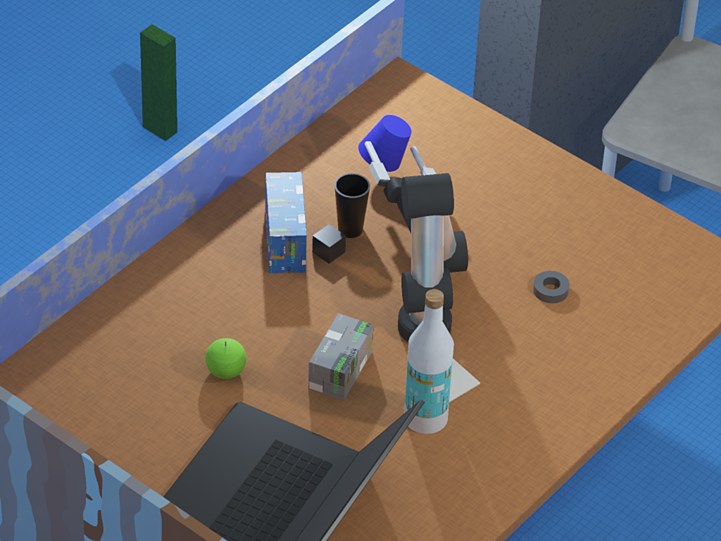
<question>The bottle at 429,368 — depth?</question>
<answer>4.69 metres.</answer>
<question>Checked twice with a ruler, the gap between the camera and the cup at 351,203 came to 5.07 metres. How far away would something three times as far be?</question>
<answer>15.21 metres.</answer>
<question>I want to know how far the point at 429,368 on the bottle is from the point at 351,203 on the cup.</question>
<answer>0.49 metres.</answer>
